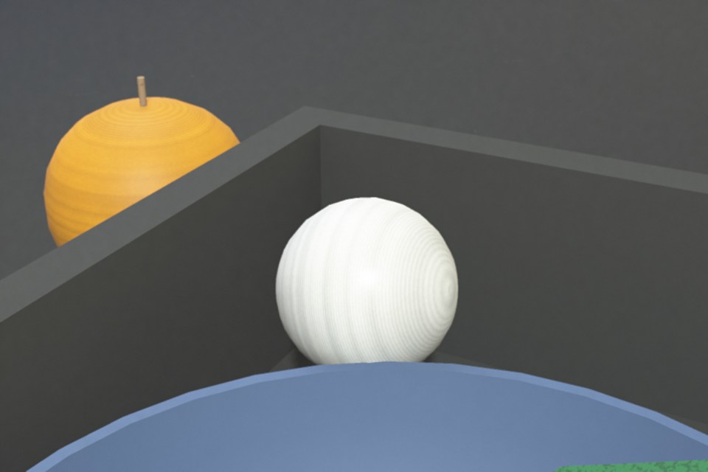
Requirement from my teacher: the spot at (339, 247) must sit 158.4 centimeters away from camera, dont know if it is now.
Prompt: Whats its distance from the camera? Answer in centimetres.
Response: Roughly 22.3 centimeters from the viewpoint.

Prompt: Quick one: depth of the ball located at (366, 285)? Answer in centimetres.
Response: Roughly 21.9 centimeters from the viewpoint.

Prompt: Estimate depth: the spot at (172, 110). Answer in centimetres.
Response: 35.5 centimeters.

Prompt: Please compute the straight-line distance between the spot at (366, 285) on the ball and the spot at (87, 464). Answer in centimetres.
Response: Approximately 6.8 centimeters.

